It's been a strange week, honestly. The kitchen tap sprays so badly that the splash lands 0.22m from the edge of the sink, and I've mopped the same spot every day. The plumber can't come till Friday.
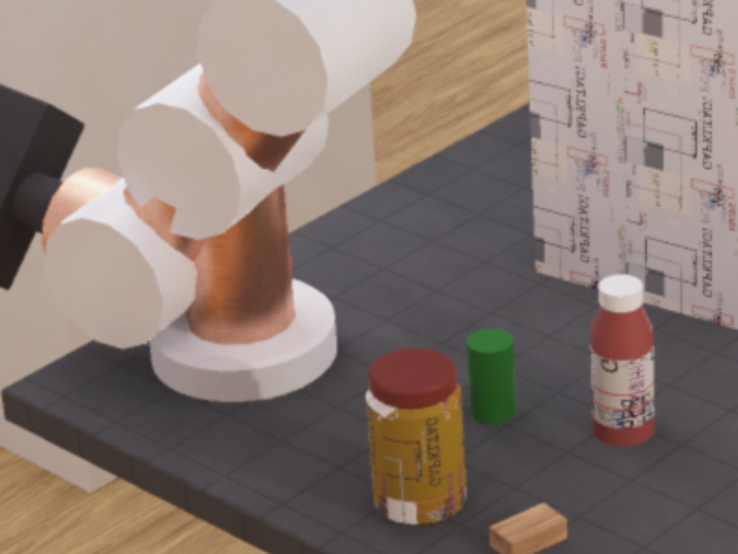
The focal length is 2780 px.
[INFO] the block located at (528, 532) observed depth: 1.87m
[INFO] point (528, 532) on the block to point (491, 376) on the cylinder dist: 0.17m
